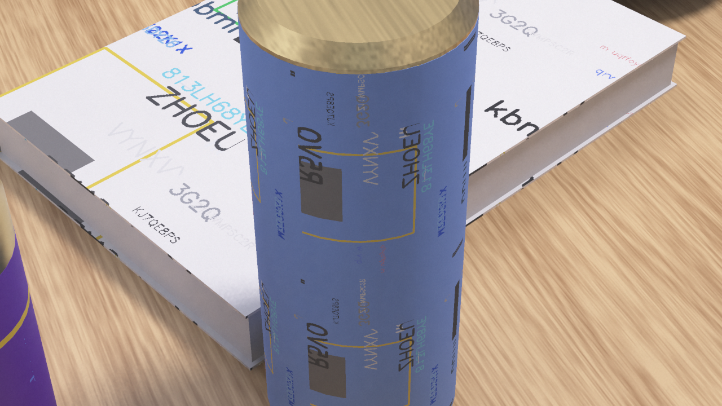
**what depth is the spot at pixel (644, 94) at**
46.8 centimetres

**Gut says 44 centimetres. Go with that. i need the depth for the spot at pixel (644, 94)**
46.8 centimetres

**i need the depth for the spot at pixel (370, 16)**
26.9 centimetres

